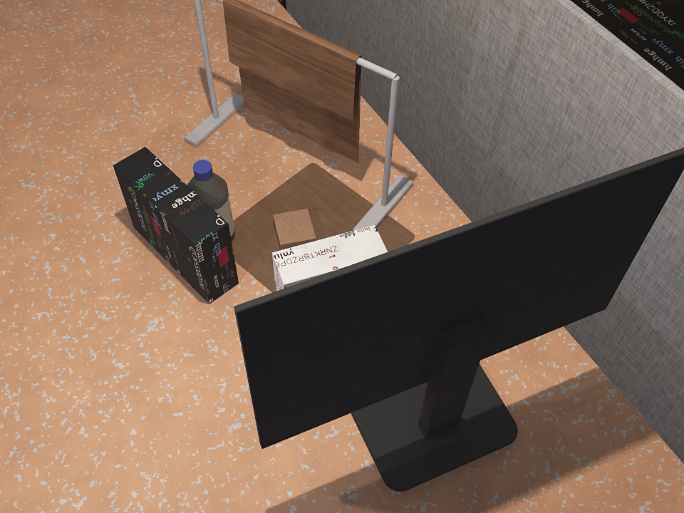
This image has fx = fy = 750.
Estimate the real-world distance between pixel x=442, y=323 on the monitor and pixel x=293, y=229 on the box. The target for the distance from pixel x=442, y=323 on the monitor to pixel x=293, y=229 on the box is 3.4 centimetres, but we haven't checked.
Approximately 48.8 centimetres.
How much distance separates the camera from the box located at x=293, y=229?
Approximately 130.7 centimetres.
